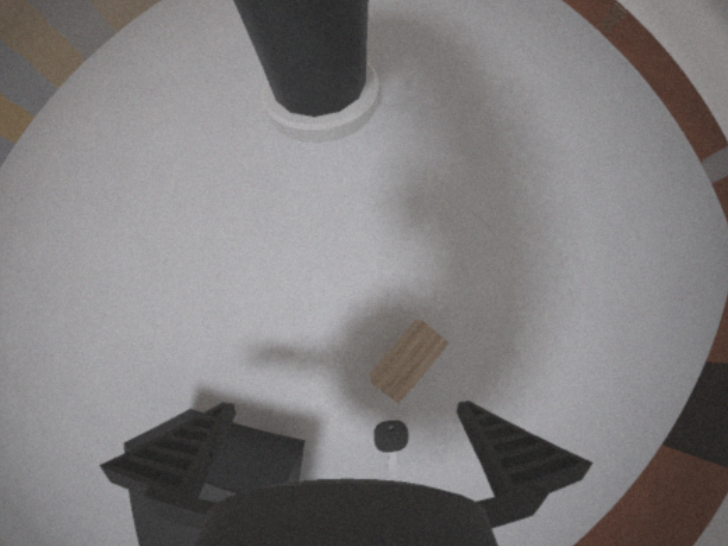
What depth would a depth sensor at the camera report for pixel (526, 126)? 8.3 in
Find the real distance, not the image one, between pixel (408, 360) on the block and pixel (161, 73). 14 in
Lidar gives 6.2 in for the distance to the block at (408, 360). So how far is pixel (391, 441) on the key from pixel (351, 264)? 4.7 in
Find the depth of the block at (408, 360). 6.2 in
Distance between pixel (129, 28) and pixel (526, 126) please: 20.8 in
